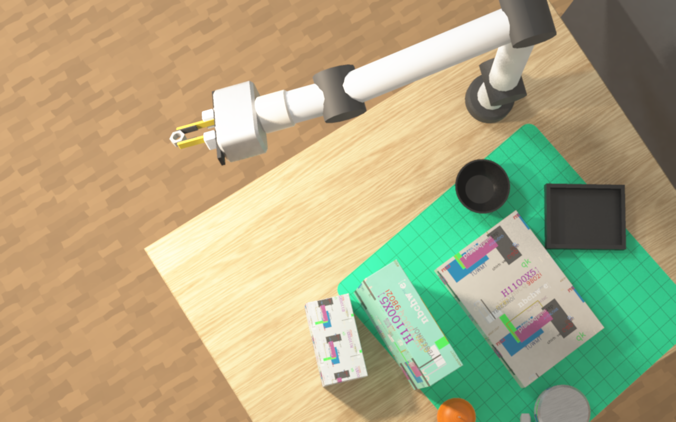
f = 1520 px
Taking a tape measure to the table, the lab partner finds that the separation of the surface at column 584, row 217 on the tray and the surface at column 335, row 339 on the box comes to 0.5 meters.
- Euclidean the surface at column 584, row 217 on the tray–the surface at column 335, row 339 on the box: 0.5 meters.
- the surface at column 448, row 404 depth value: 2.5 meters.
